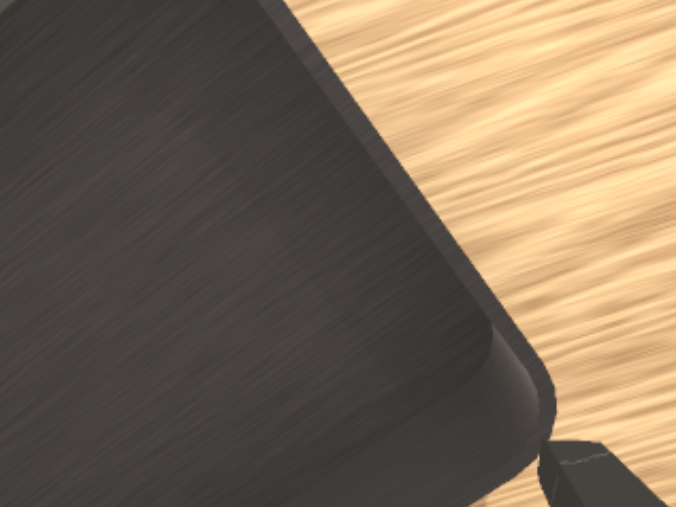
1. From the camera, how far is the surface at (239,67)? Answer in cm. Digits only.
19.3
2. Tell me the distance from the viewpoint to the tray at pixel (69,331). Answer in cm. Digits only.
20.7
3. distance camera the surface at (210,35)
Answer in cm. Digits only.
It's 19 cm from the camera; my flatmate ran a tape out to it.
19
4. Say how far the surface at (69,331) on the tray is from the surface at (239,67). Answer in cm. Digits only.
7.6
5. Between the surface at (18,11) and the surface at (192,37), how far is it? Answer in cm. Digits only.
3.8
